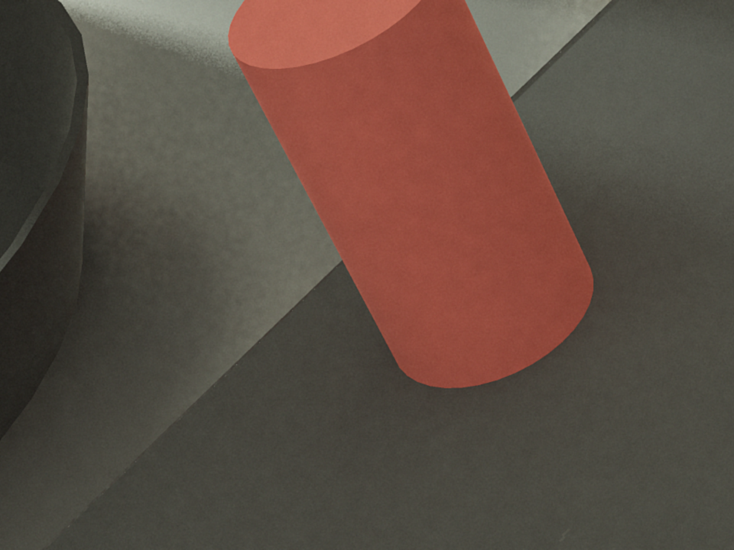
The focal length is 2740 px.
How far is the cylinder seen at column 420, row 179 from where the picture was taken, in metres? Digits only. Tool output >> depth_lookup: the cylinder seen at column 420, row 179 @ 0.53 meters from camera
0.53
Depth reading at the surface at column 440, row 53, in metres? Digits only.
0.522
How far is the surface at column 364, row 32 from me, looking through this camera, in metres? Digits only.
0.516
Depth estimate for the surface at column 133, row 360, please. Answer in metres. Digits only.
0.618
